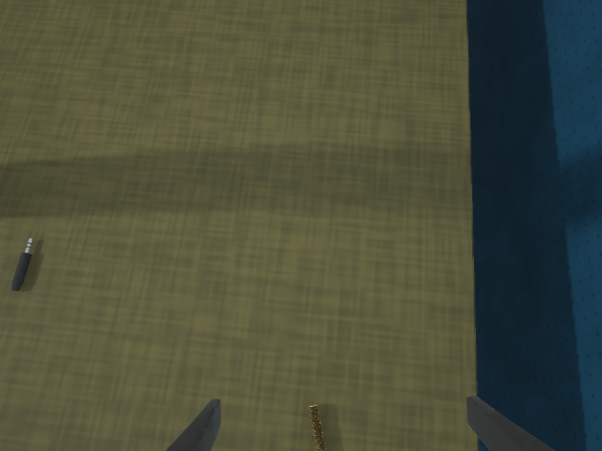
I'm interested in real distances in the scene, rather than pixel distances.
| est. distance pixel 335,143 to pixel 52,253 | 277mm |
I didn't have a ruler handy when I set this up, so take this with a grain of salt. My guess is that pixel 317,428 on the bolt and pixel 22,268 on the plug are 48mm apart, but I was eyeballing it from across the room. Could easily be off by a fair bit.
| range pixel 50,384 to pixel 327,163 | 302mm |
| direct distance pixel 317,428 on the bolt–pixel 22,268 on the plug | 283mm |
